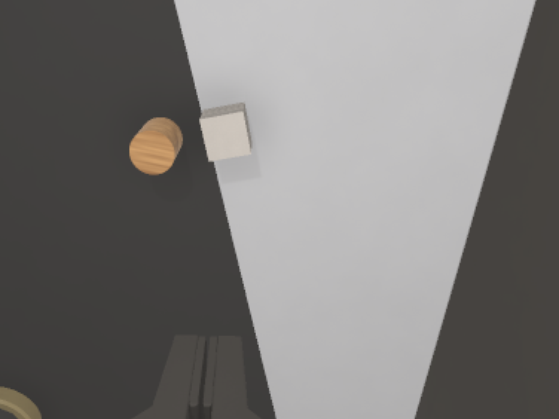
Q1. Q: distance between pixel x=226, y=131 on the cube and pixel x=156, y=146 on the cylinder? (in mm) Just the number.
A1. 56

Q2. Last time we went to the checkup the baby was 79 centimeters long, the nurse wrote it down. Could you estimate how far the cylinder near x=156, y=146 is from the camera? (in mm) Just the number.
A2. 383

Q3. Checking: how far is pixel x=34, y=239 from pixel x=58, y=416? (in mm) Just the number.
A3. 235

